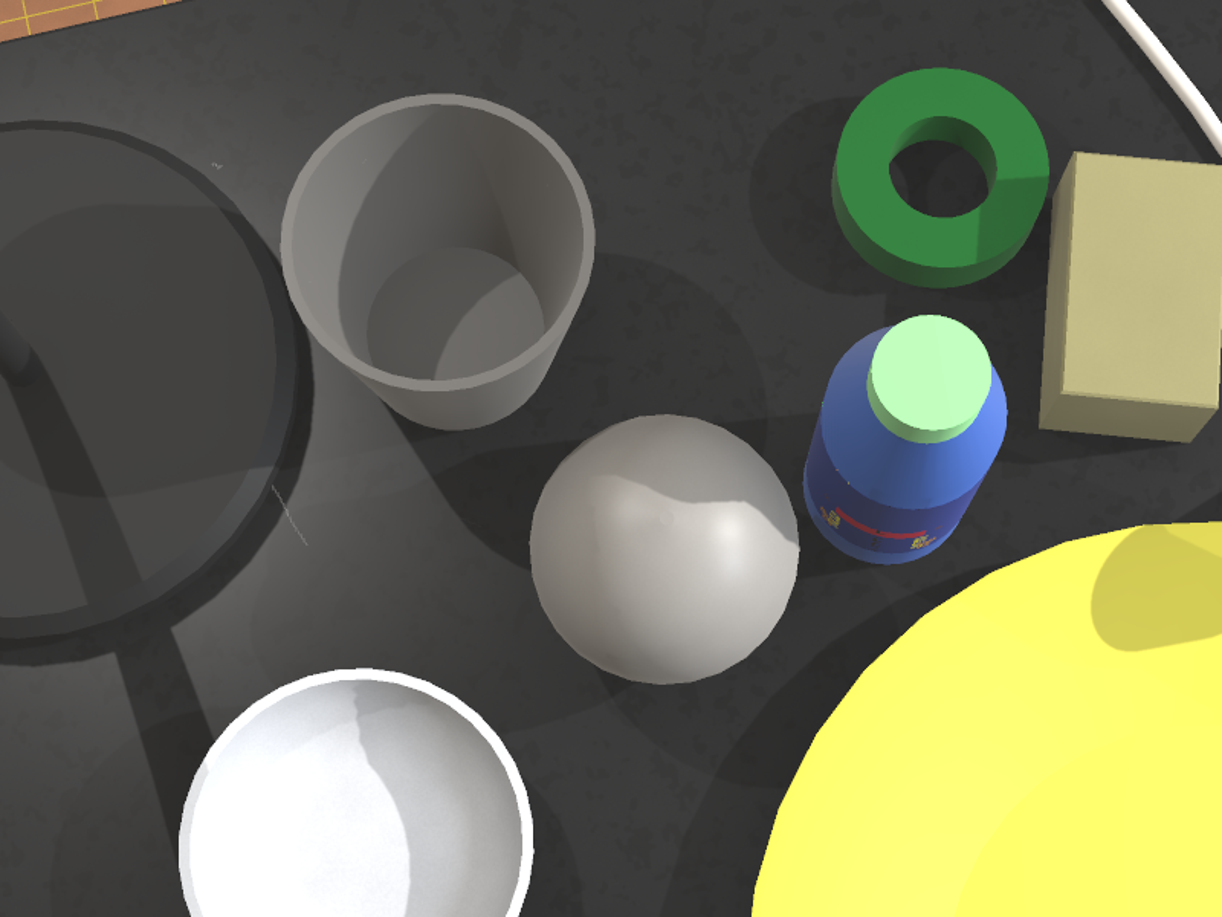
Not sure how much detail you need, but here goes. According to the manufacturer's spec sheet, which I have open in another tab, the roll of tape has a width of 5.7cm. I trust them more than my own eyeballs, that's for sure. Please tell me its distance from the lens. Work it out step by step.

Actual size ≈ 5.7 cm (from the question)
Opposite edges: (838, 144), (1038, 211)
Size in the image = √((1038 − 838)² + (211 − 144)²) = 211 px
Focal length ≈ 2600 px
Depth = focal length × actual size / size in the image = 2600 × 5.7 / 211 = 70.2 cm
